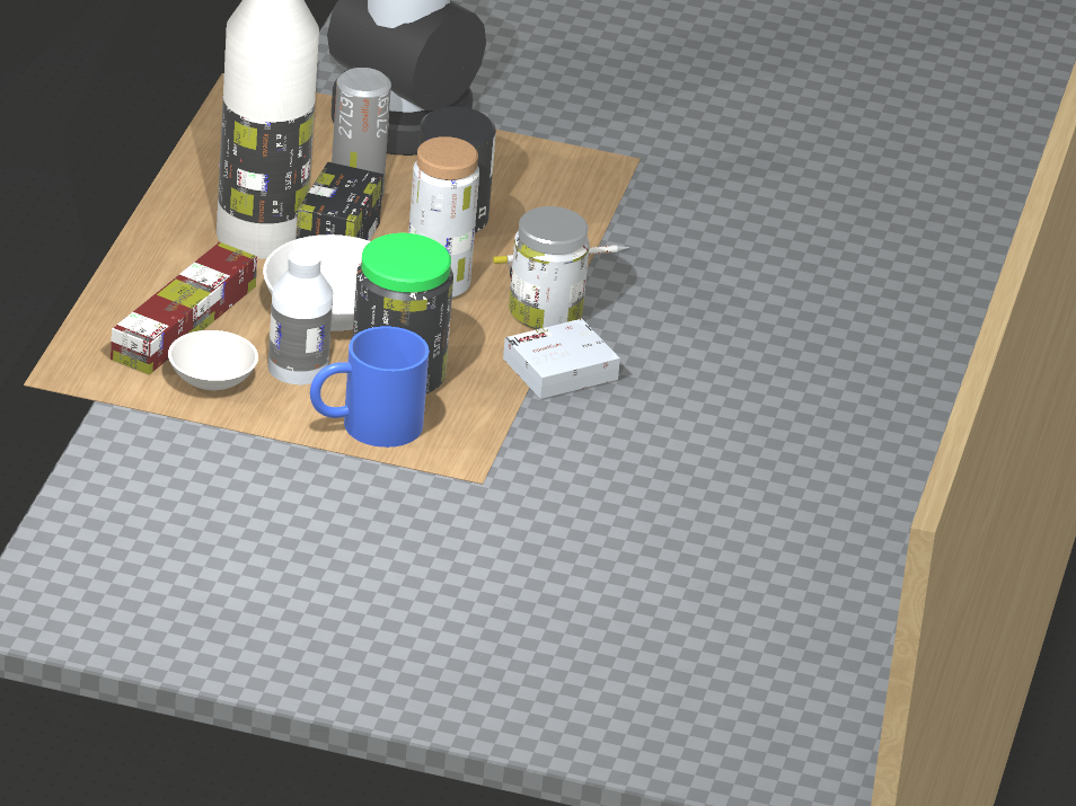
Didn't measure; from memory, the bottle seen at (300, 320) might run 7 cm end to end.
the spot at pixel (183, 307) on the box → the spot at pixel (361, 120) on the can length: 30 cm
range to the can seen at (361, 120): 504 cm
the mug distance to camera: 473 cm
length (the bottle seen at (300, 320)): 13 cm
